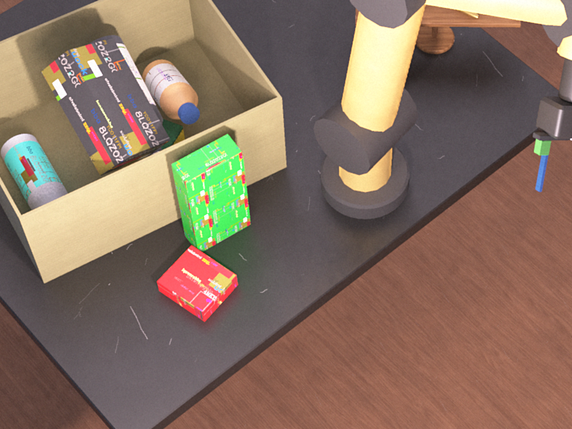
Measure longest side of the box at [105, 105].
Probably 0.18 m.

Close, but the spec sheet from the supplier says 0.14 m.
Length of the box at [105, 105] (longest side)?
I'll go with the given 0.14 m.

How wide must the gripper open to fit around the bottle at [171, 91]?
0.04 m

